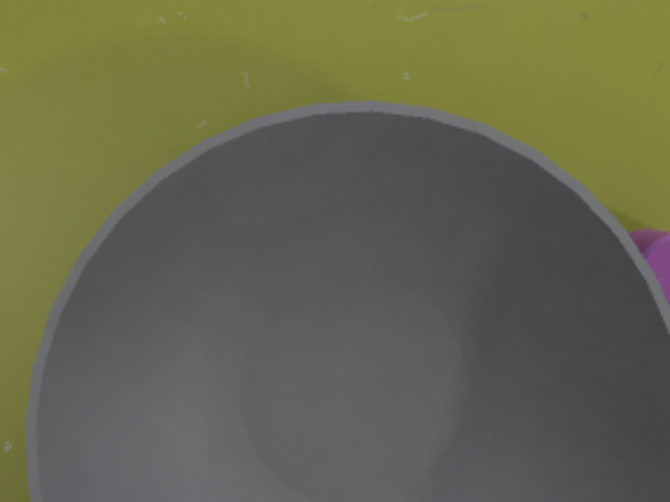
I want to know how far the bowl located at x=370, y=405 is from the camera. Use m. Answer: 0.3 meters
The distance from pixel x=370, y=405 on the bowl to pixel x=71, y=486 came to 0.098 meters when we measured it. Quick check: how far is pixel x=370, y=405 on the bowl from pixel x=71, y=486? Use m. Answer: 0.098 meters
